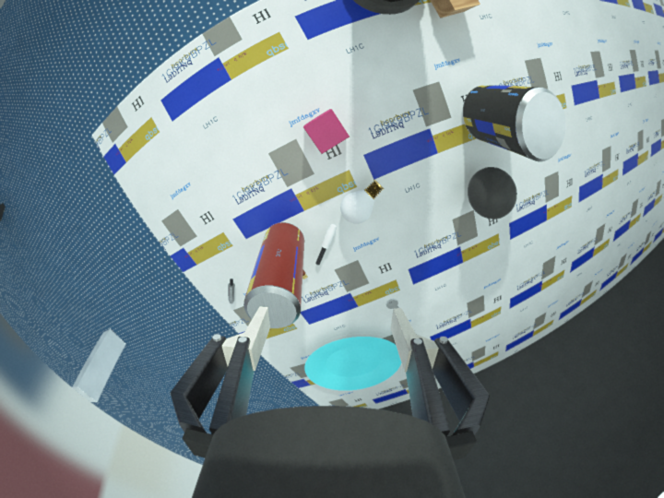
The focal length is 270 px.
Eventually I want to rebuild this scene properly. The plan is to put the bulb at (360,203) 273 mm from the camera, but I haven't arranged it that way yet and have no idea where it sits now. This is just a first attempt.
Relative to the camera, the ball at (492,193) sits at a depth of 263 mm.
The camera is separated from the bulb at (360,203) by 290 mm.
